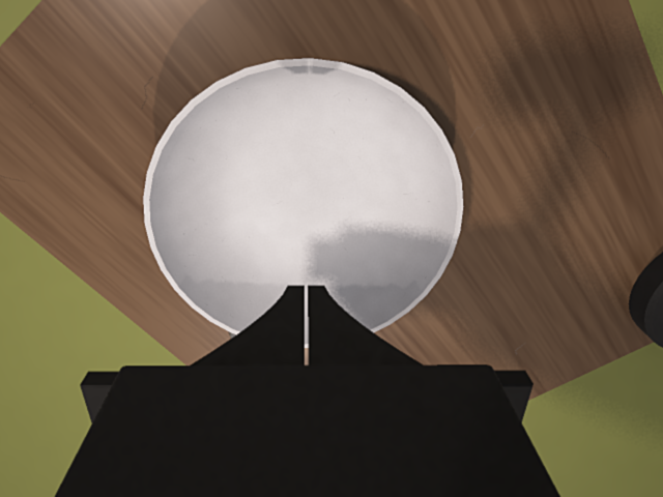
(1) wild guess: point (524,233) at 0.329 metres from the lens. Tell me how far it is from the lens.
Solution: roughly 0.302 metres
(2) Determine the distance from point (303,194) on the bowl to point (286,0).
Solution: roughly 0.103 metres
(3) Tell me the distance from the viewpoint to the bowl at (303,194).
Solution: roughly 0.274 metres
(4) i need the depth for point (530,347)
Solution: roughly 0.352 metres
